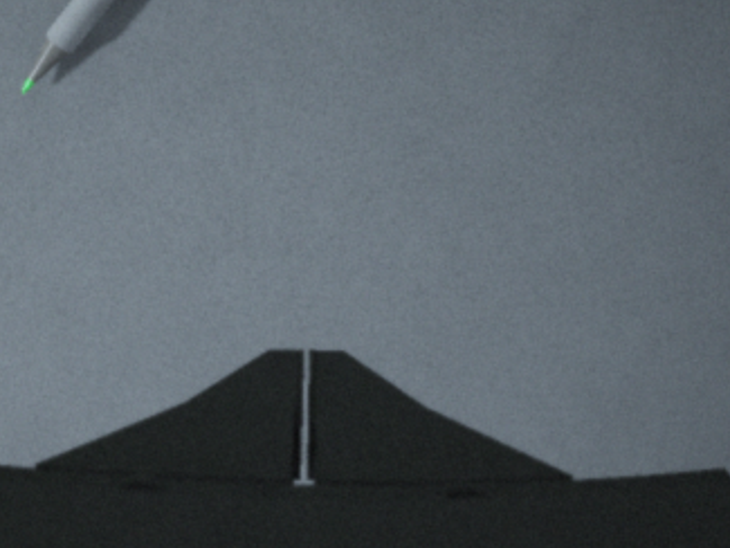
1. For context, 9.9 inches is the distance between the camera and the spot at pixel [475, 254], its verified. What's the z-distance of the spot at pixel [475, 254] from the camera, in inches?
9.9
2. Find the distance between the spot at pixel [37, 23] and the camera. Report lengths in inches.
8.1
